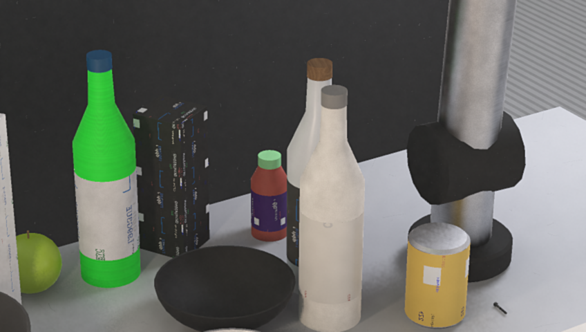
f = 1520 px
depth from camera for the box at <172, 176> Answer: 1.93 m
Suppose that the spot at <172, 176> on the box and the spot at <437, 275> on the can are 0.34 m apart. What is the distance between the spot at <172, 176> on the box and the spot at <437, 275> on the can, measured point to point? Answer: 0.34 m
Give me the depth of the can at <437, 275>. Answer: 1.67 m
